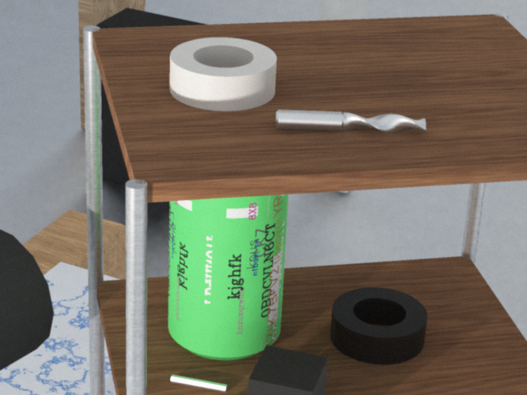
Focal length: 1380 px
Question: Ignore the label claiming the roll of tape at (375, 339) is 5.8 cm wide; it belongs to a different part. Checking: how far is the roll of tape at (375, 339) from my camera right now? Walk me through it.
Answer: Physical size ~ 5.6 cm
Opposite edges: (331, 320), (425, 331)
Apparent size = sqrt((425 - 331)**2 + (331 - 320)**2) = 95 px
Distance from the camera = focal length * physical size / apparent size = 1380 * 5.6 / 95 = 81.3 cm
